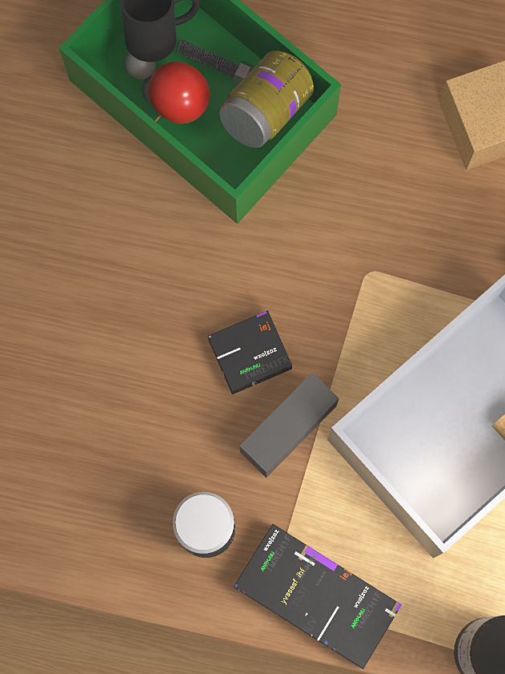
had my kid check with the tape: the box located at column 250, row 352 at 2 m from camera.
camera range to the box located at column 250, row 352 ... 2 m.
